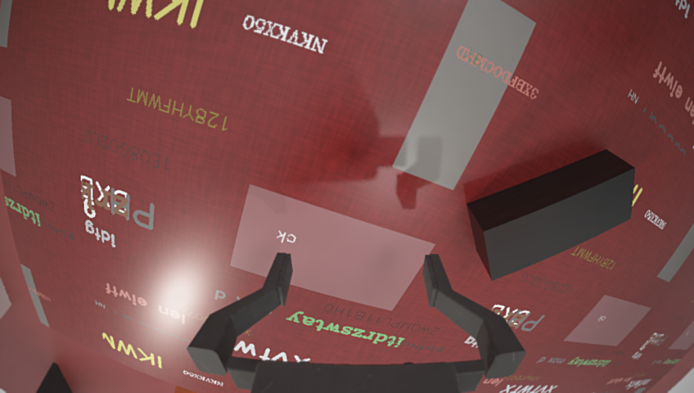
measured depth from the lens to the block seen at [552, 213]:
16.4 centimetres
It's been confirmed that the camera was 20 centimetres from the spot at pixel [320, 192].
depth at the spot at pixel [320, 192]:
20 centimetres
